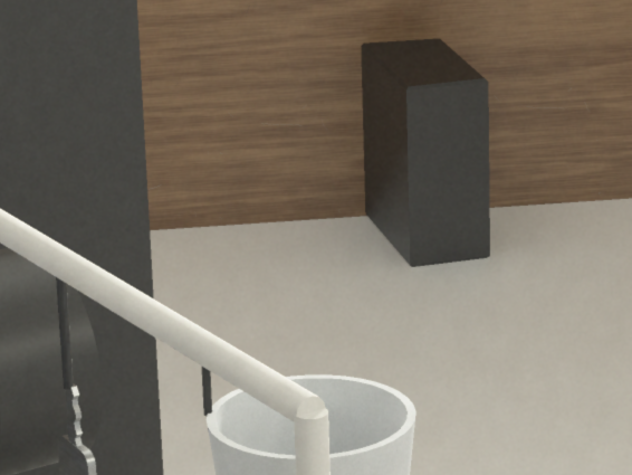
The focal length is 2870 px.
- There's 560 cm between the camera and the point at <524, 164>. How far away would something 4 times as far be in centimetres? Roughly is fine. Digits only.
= 2240
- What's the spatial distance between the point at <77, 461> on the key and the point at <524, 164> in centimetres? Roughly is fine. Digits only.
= 414
